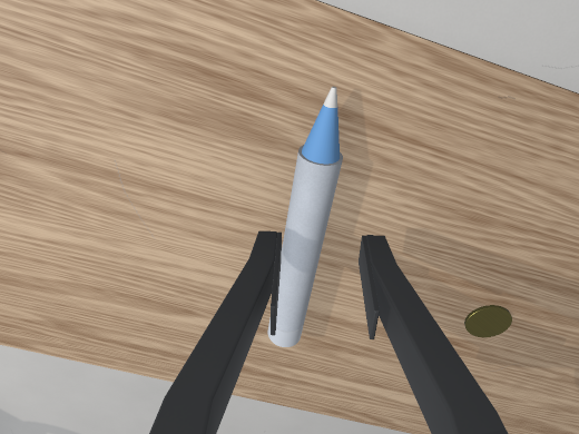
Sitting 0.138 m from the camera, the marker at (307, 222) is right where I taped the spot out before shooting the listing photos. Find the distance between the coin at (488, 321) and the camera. 0.179 m
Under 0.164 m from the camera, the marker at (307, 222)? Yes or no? yes
